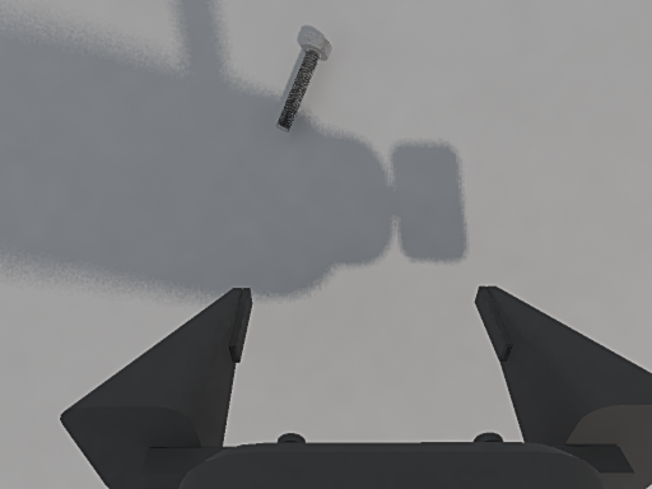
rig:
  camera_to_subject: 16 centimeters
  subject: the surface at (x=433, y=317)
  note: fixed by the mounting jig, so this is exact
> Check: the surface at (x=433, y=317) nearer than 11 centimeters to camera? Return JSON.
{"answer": false}
